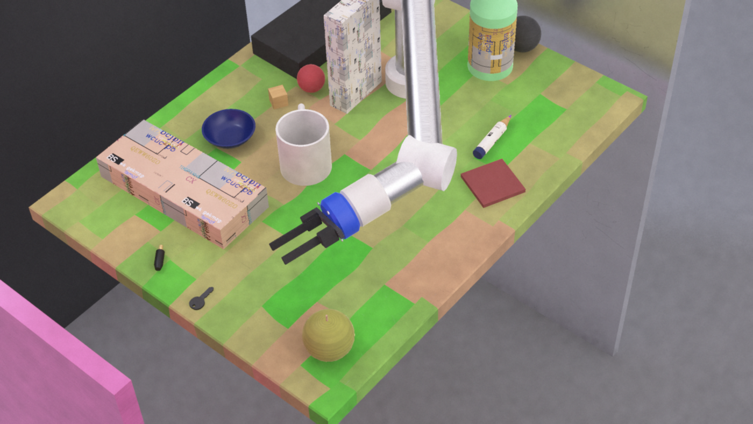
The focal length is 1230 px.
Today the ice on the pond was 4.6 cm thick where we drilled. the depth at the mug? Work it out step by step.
Physical span ≈ 7.3 cm
Edges: (277, 147), (330, 141)
Apparent span = sqrt((330 - 277)^2 + (147 - 141)^2) = 53 px
Distance from the camera = focal length * physical span / apparent span = 1230 * 7.3 / 53 = 169.4 cm
